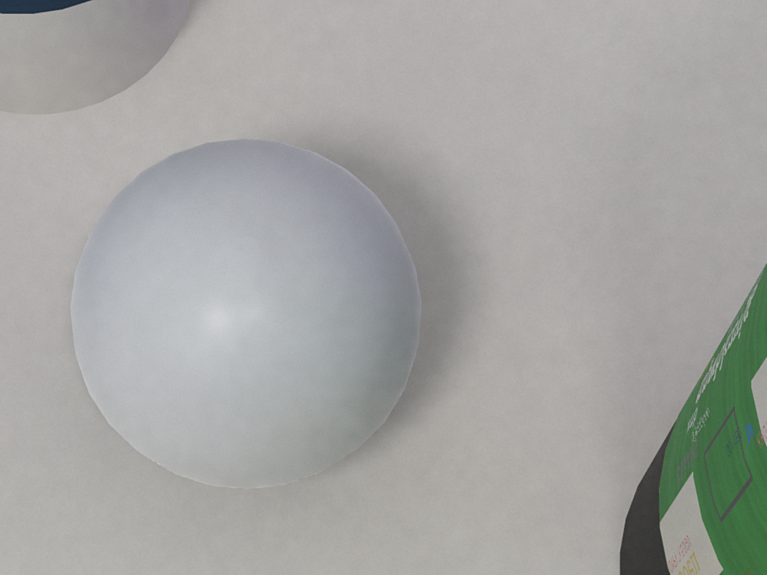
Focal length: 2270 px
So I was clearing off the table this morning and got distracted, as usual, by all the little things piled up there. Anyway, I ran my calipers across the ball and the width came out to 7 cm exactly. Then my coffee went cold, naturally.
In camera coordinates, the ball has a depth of 43 cm.
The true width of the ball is 7 cm.
